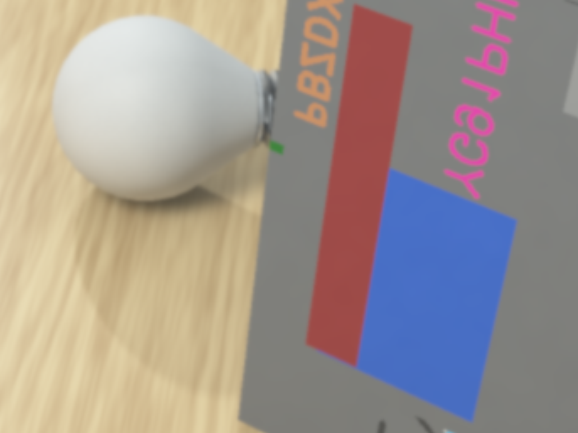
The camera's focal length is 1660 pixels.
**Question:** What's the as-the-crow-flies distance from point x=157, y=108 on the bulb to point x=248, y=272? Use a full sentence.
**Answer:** The distance from point x=157, y=108 on the bulb to point x=248, y=272 is 3.1 centimetres.

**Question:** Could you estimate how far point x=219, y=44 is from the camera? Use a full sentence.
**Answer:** The depth at point x=219, y=44 is 33.9 centimetres.

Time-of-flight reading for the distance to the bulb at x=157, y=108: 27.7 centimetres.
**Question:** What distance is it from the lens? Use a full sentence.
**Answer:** Seen from the camera, the bulb at x=157, y=108 lies at a depth of 27.7 centimetres.

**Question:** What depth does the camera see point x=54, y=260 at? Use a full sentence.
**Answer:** Point x=54, y=260 has a depth from the camera of 28.1 centimetres.

